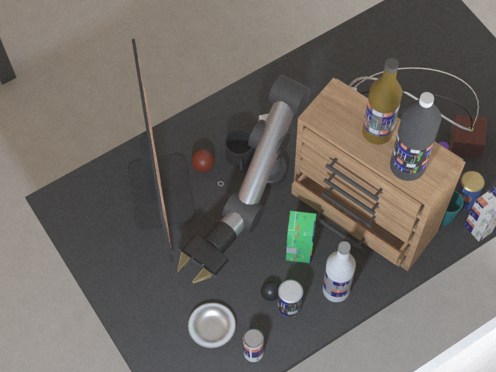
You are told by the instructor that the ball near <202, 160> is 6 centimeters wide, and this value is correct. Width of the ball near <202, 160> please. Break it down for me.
Physical size: about 6.0 cm (as stated)
So the width is 6.0 cm.
